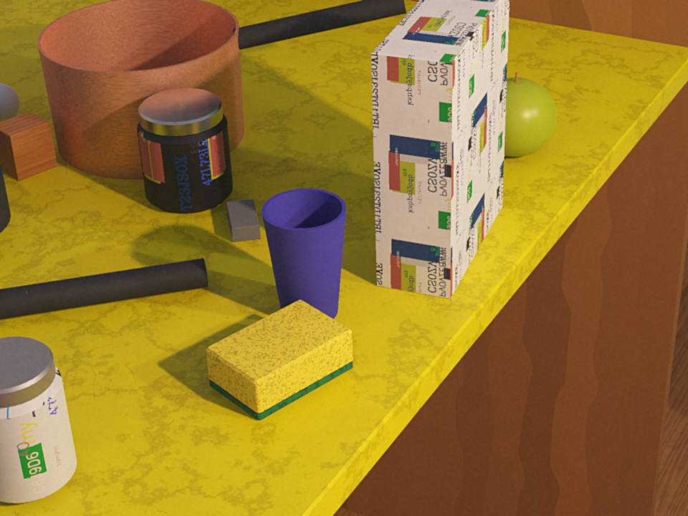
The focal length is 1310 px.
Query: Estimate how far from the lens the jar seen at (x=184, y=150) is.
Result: 1182 millimetres from the camera.
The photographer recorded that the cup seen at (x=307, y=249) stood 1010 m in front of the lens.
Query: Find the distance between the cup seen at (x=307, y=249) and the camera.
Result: That 1010 m doesn't fit this picture. I'd estimate 1010 millimetres.
